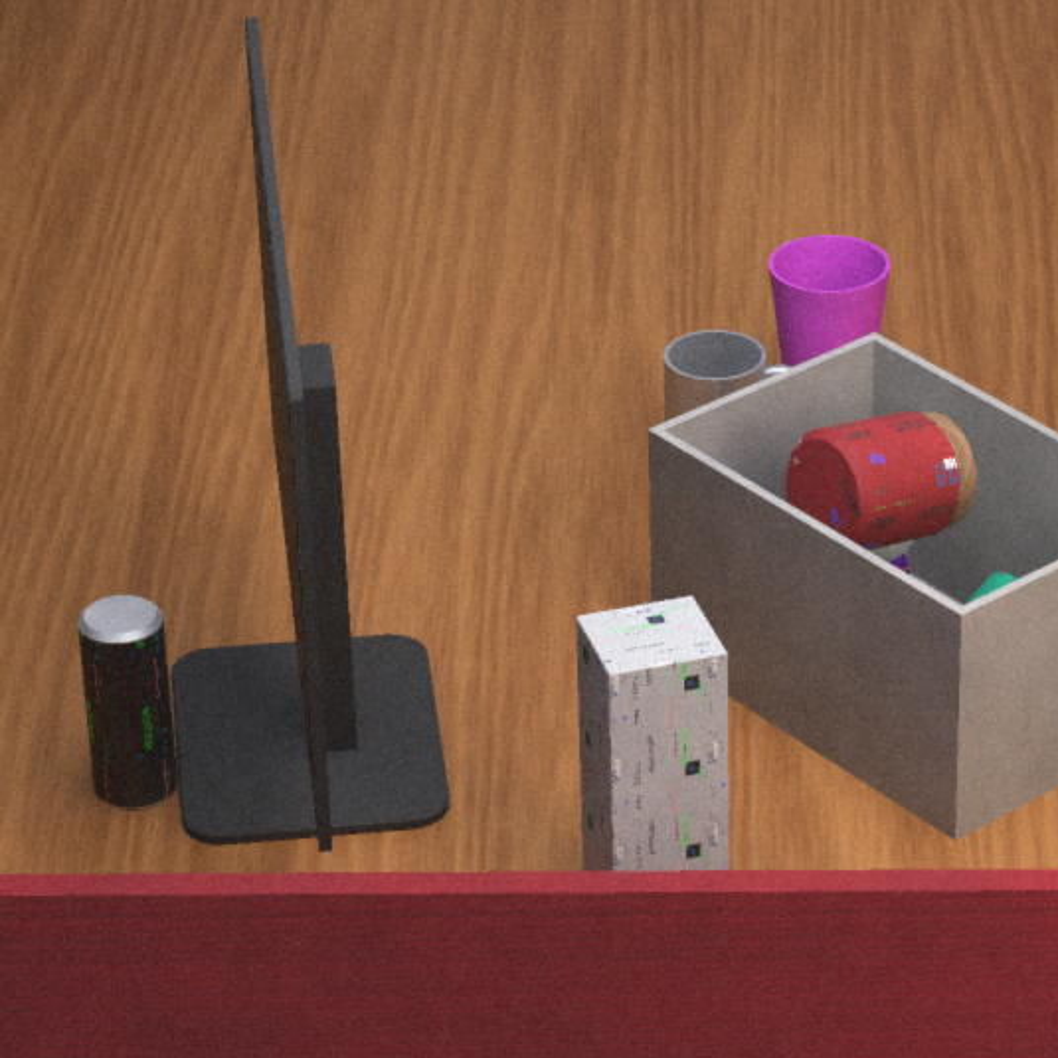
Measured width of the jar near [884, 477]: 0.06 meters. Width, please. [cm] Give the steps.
Real span = 6.0 cm, as given
No estimate is needed, so the answer is 6.0 cm.
